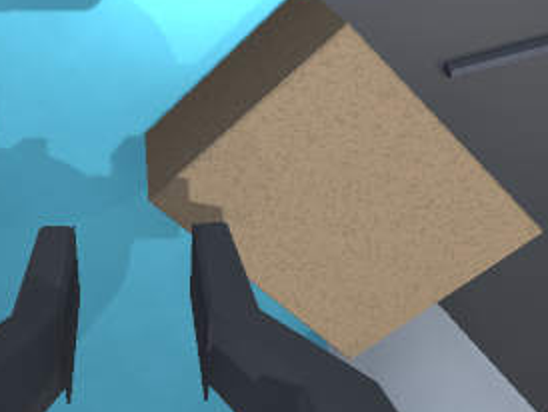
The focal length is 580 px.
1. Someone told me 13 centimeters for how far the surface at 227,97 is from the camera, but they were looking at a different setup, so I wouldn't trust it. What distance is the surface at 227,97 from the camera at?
16.6 centimeters.
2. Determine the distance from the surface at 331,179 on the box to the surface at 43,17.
9.9 centimeters.
